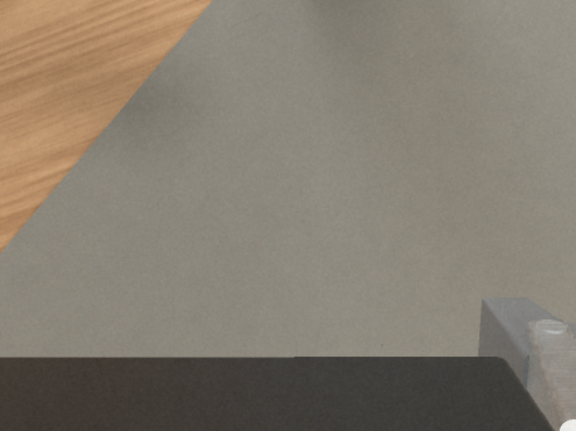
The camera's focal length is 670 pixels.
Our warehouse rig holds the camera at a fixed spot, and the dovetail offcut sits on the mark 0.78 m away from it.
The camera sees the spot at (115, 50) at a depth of 0.26 m.
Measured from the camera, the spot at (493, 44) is 0.25 m away.
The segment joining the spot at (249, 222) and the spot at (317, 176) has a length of 0.03 m.
